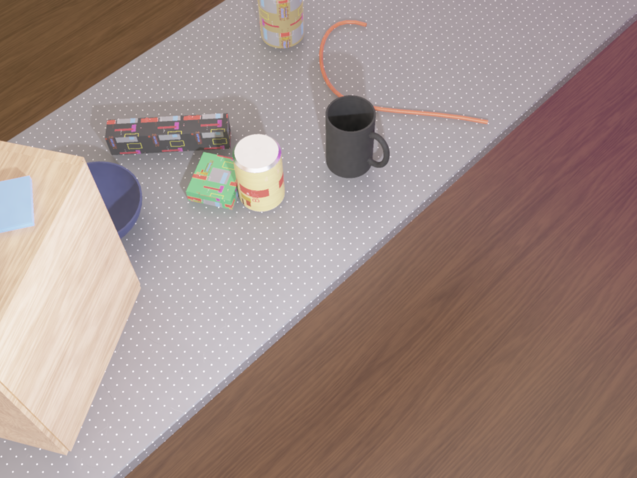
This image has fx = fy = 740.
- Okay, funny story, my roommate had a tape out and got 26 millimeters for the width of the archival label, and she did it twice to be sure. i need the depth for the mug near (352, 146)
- 1154 millimeters
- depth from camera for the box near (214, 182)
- 1190 millimeters
